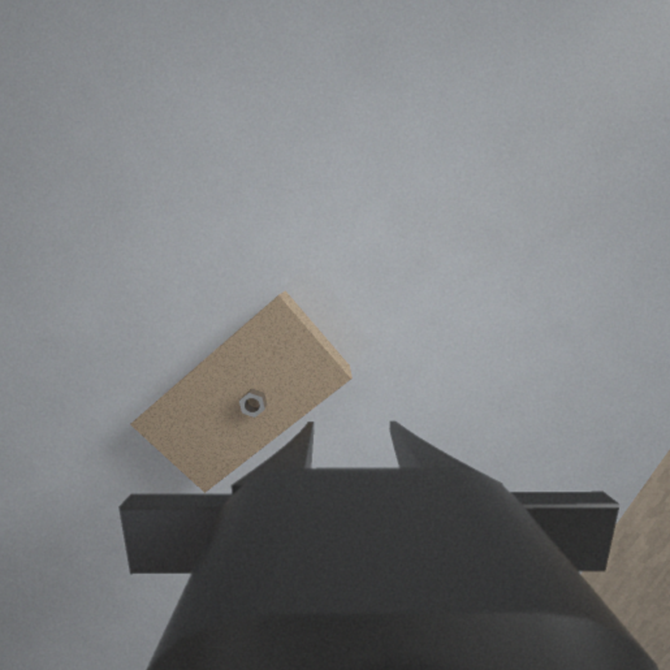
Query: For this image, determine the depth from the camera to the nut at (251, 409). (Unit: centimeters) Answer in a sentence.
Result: The distance from the camera to the nut at (251, 409) is 21.4 cm.
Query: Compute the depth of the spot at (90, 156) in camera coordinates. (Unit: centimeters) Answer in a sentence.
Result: Along the camera's viewing axis, the spot at (90, 156) is 21 cm out.
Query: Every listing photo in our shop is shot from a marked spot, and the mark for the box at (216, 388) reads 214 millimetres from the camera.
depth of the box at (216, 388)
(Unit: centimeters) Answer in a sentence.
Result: The range from the camera to the box at (216, 388) is 21.4 cm.
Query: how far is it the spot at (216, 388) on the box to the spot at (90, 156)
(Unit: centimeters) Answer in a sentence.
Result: As the crow flies, the spot at (216, 388) on the box to the spot at (90, 156) is 18 cm.
